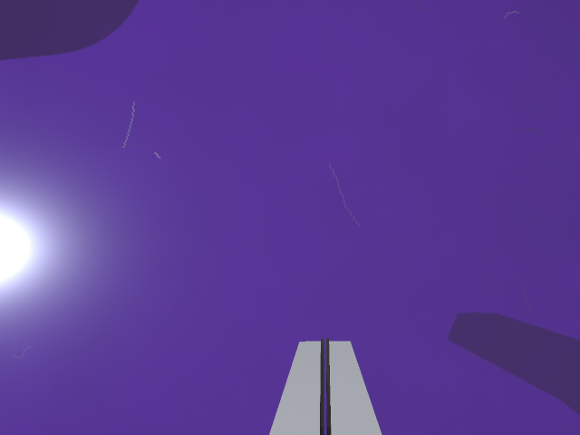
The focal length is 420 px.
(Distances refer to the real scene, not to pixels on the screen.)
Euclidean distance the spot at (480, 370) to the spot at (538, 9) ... 158 mm.
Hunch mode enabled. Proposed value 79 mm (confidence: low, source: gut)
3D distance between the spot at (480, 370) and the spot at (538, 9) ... 158 mm.
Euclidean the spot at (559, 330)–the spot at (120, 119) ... 208 mm.
